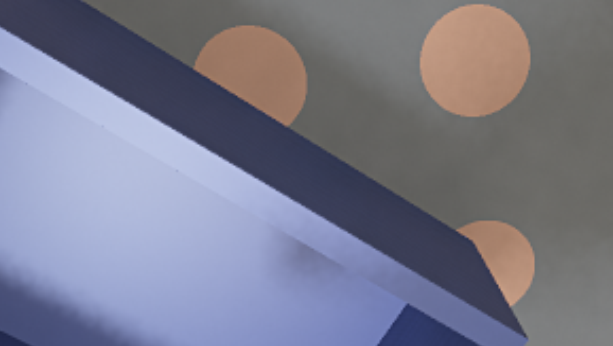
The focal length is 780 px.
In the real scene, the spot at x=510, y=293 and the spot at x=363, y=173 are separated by 2.2 inches, point to point.
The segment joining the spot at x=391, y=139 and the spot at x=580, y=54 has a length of 2.1 inches.
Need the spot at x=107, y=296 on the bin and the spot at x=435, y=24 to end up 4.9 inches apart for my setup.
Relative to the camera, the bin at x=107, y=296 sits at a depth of 8.5 inches.
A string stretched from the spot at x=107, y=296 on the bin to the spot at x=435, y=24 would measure 4.5 inches.
